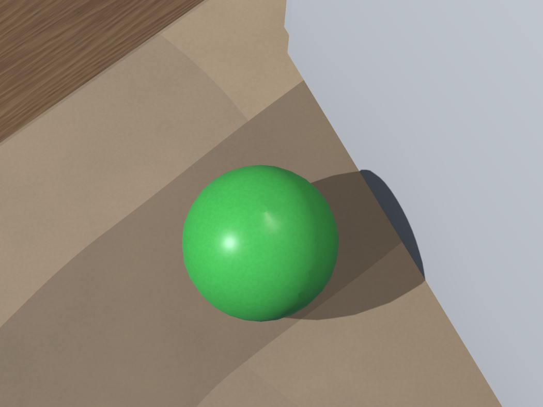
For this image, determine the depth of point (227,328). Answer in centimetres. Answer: 42.7 cm, roughly.
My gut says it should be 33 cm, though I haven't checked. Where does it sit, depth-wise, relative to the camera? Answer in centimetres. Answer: 42.7 cm.
